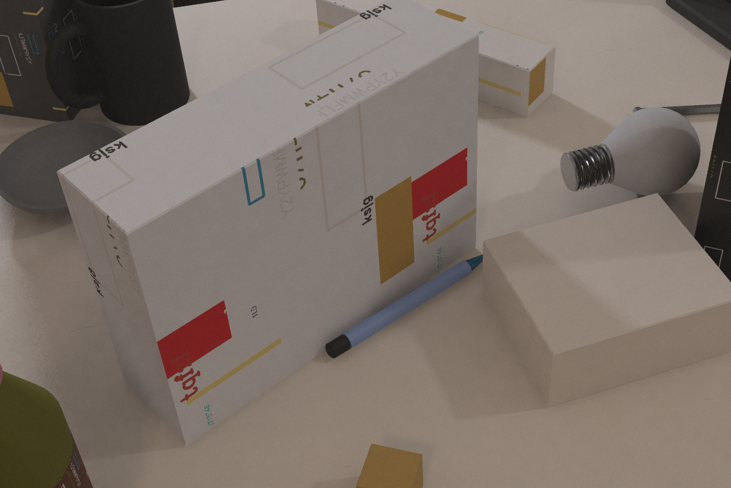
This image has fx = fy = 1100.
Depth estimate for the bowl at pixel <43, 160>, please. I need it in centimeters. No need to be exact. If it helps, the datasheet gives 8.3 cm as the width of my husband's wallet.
about 77 cm
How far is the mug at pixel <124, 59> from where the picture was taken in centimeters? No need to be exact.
about 76 cm
